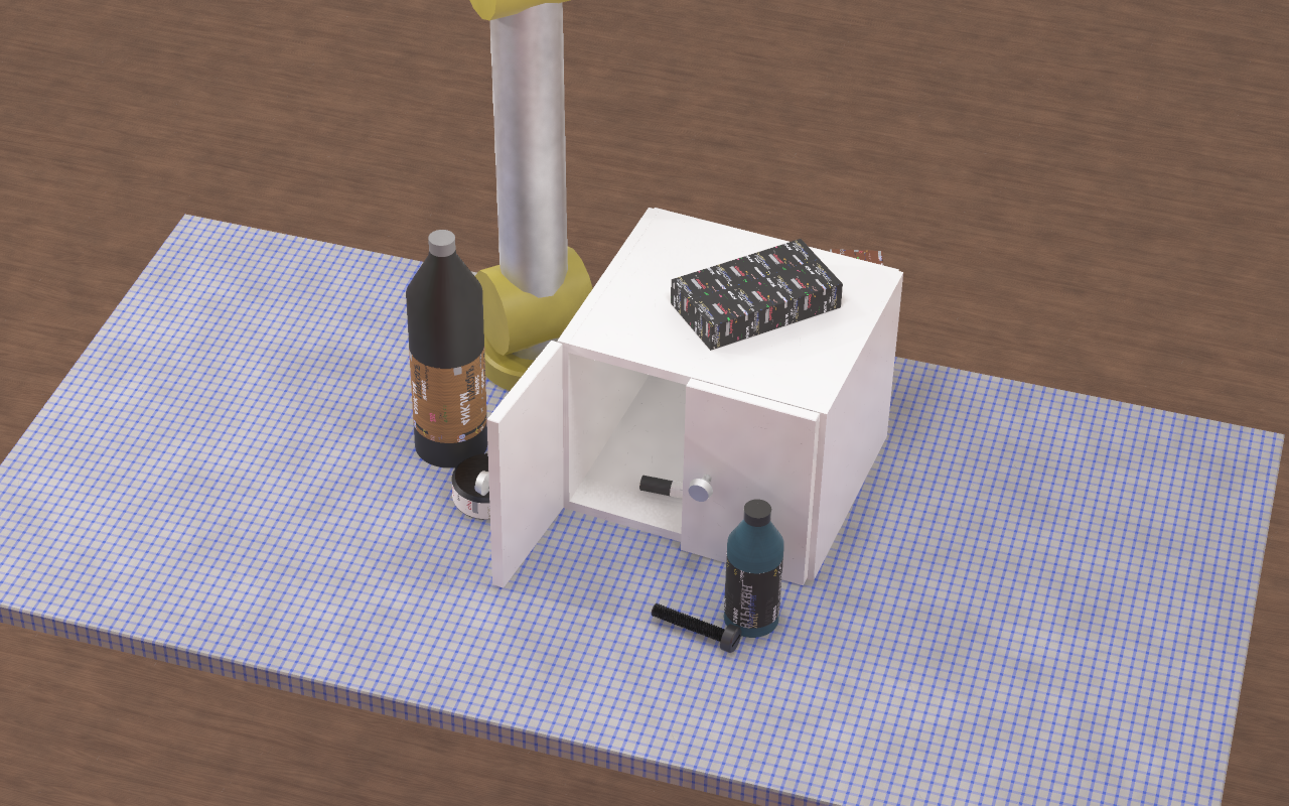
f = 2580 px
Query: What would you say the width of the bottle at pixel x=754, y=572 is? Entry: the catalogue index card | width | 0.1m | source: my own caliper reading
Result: 0.06m
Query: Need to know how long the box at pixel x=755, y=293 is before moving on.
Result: 0.18m
